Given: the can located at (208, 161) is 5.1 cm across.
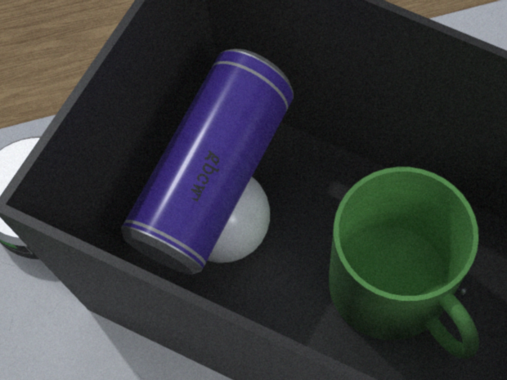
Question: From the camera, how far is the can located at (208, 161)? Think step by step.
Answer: Physical size ≈ 5.1 cm (given)
Endpoints: (172, 138), (249, 181)
Size in pixels = √((249 − 172)² + (181 − 138)²) = 88 px
Focal length ≈ 740 px
Depth = focal length × physical size ÷ size in pixels = 740 × 5.1 ÷ 88 = 42.9 cm
